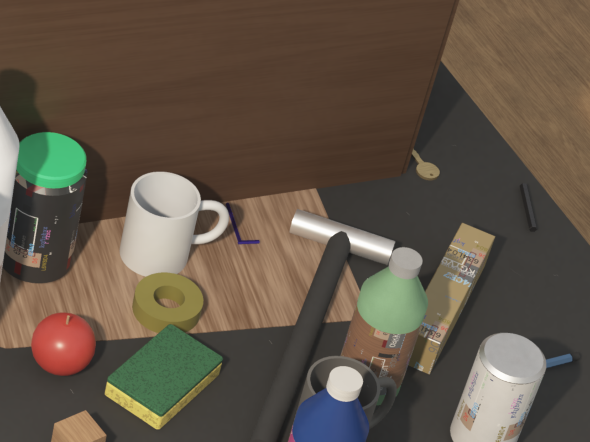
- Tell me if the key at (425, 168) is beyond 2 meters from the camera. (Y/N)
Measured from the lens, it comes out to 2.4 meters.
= Y.
